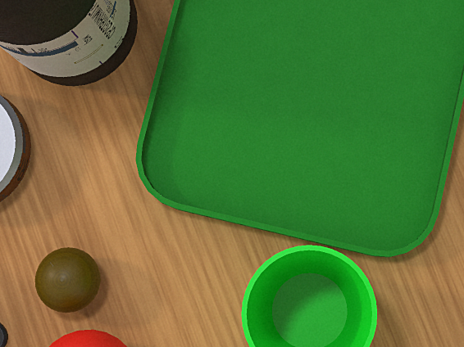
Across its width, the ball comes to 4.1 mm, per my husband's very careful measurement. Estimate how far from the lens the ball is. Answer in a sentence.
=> The depth is 85.3 centimetres.
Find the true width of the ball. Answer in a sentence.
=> That 4.1 mm doesn't fit this picture. I'd estimate 4.1 centimetres.
